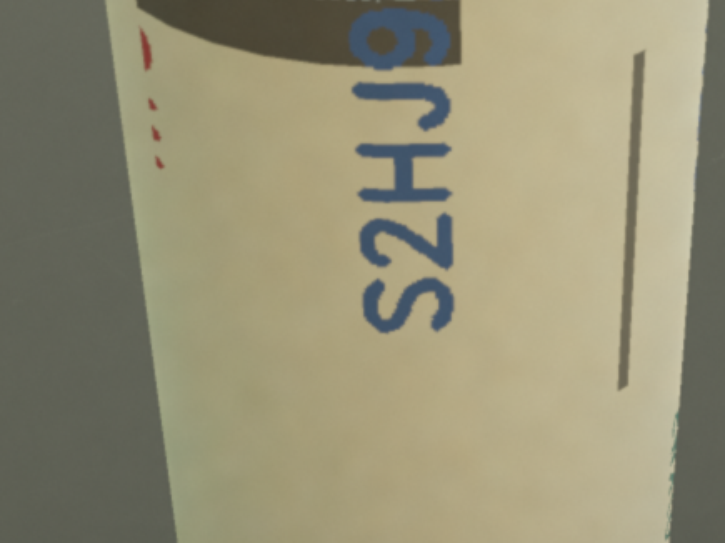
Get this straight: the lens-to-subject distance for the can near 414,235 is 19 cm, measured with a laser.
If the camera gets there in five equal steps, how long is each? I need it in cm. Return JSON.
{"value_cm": 3.8}

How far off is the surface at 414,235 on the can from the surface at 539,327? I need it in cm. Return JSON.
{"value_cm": 1.9}

